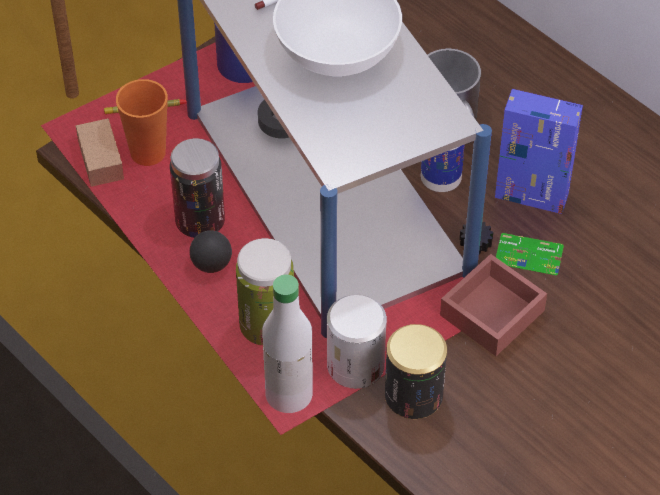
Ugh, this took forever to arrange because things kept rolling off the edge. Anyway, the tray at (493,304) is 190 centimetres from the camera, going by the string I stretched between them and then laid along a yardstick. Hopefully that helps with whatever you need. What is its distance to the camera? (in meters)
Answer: 1.9 m
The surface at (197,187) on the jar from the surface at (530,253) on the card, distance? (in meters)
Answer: roughly 0.36 m
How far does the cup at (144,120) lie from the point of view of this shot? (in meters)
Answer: roughly 1.95 m
